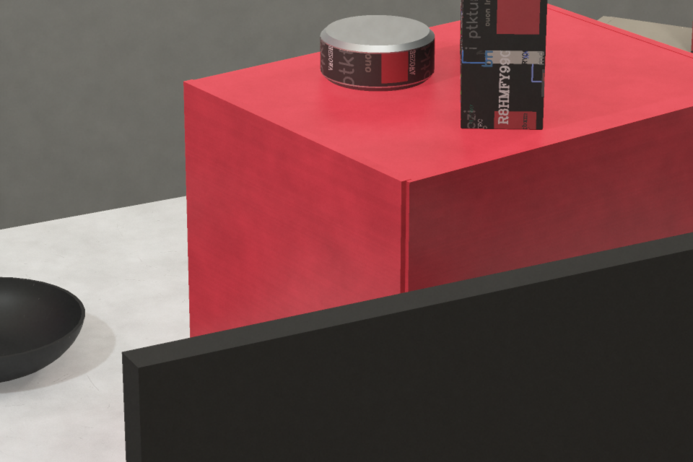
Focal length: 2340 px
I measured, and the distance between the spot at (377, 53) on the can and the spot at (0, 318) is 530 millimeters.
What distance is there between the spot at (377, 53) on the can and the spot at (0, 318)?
Measured in 3D, the distance from the spot at (377, 53) on the can to the spot at (0, 318) is 530 millimeters.
